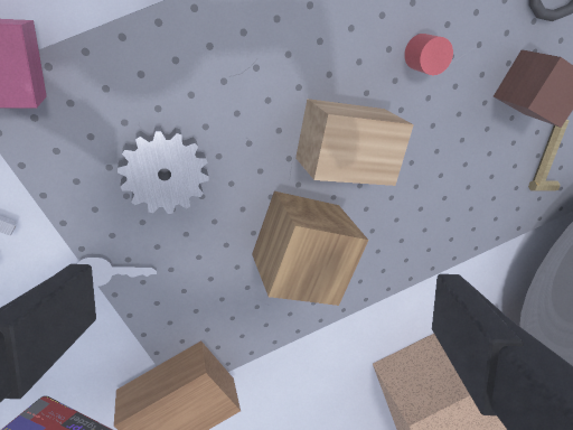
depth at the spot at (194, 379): 26.7 cm
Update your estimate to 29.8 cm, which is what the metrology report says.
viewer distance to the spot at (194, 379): 29.8 cm
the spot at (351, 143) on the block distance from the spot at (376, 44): 6.4 cm
